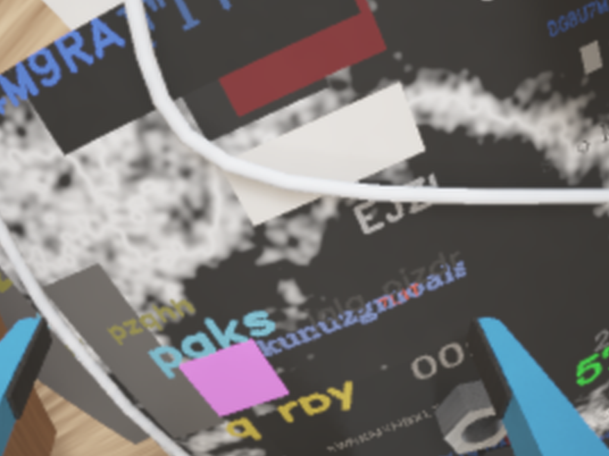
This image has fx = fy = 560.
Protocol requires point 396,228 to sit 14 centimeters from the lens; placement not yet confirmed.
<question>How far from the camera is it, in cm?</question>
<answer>19.6 centimeters</answer>
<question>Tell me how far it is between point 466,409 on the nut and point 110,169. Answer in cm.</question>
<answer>17.7 centimeters</answer>
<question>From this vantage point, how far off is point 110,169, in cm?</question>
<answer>17.1 centimeters</answer>
